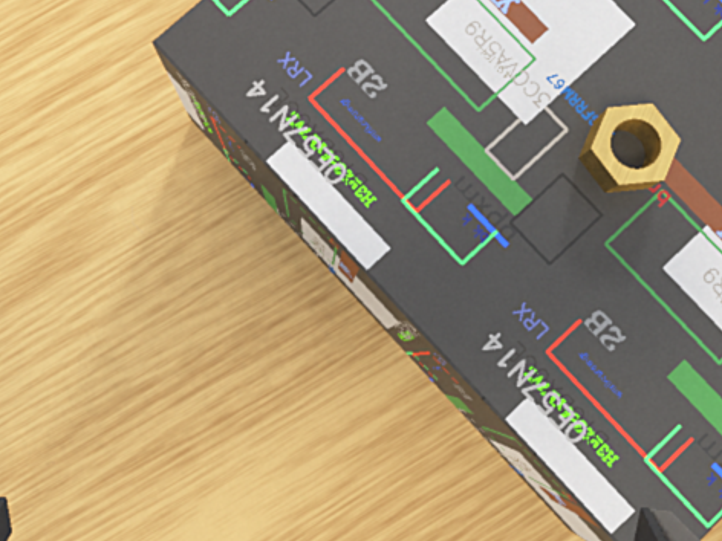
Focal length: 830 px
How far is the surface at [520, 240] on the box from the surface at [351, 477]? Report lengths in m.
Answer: About 0.106m, straight-line.
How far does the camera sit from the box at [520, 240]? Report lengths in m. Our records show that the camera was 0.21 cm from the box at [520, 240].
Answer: About 0.209m, going by the photo. Is 0.21 cm a typo?
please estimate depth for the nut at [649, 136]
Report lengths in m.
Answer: 0.209m or so.
